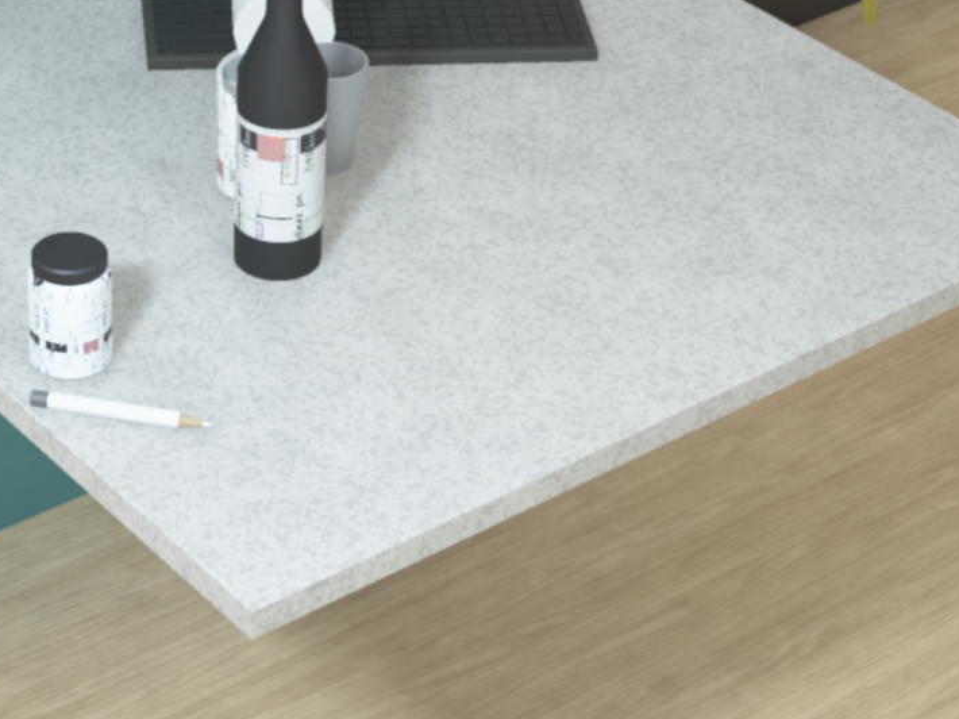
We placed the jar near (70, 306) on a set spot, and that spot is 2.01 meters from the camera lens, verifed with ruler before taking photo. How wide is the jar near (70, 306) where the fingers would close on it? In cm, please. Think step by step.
Depth = 201.0 cm (given)
Edge pixels: (29, 305), (111, 305)
Size in the image = 111 - 29 = 82 px
Focal length ≈ 2990 px
True size = depth × size in the image / focal length = 201.0 × 82 / 2990 = 5.5 cm
